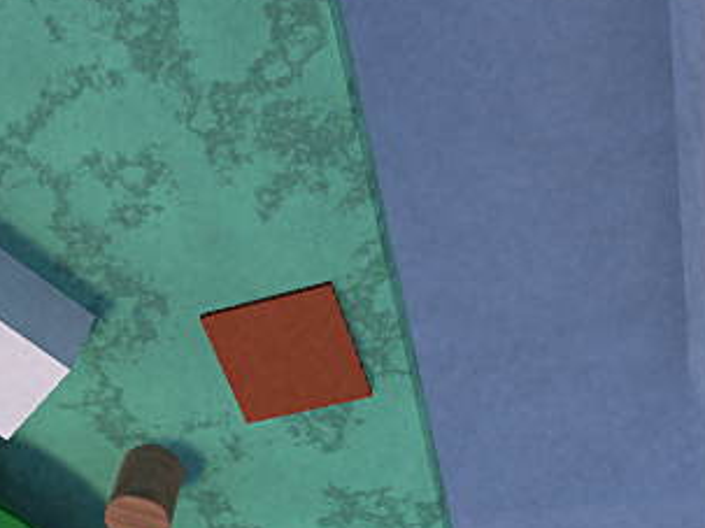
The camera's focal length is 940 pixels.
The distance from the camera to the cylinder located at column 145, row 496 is 37 cm.
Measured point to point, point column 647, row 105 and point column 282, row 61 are 84 cm apart.
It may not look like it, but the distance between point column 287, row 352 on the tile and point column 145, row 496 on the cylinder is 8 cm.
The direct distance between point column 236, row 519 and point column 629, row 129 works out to 79 cm.
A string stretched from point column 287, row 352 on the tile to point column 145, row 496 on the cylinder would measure 8 cm.
